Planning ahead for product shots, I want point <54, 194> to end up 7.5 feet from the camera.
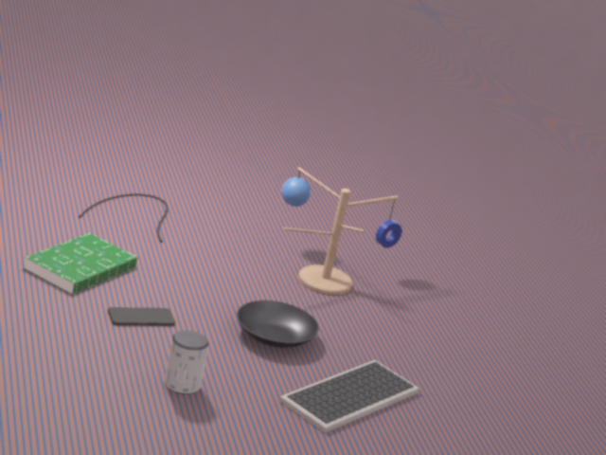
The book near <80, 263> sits 10.2 feet from the camera.
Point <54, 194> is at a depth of 11.4 feet.
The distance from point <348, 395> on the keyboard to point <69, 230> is 2.9 feet.
